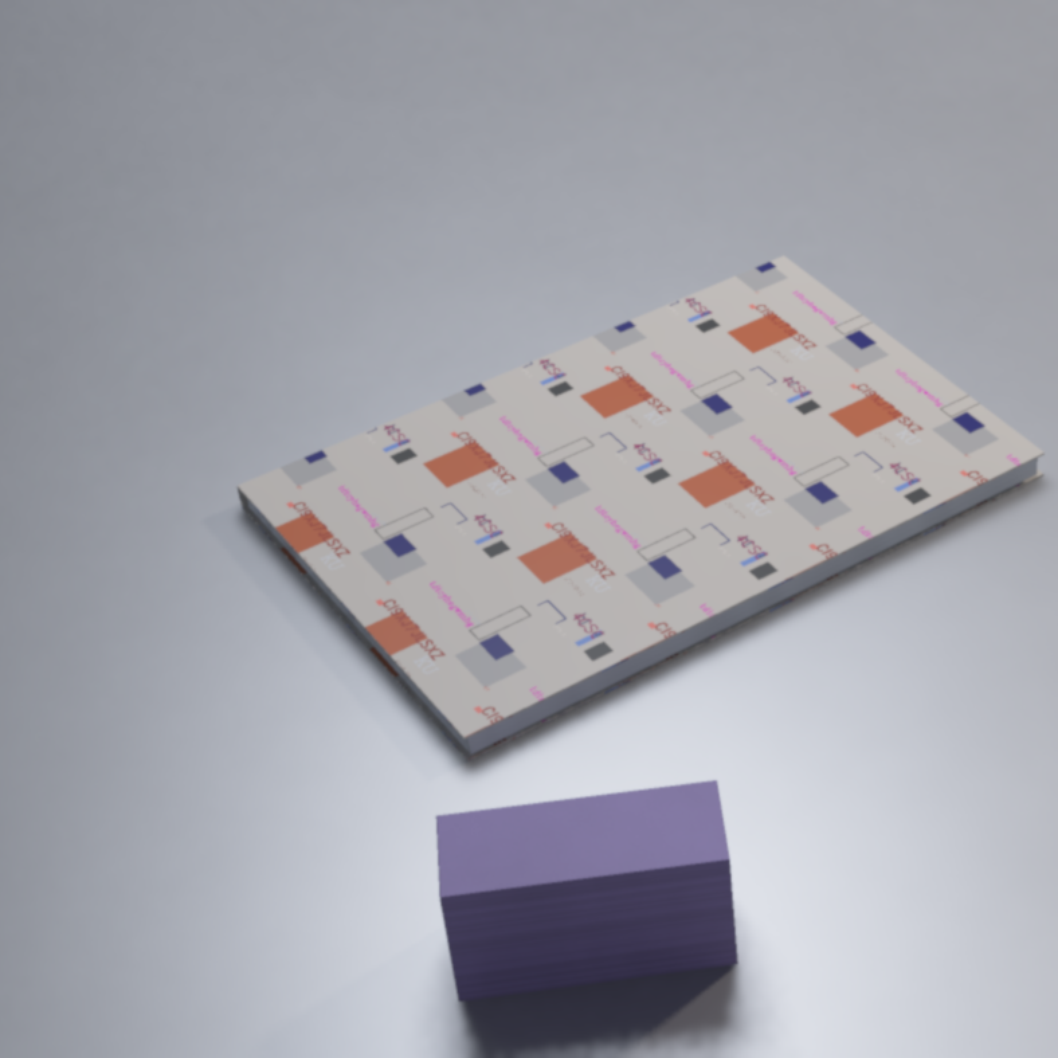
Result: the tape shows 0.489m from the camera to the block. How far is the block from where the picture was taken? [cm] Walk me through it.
Depth ≈ 48.9 cm (given)
Answer: 48.9 cm
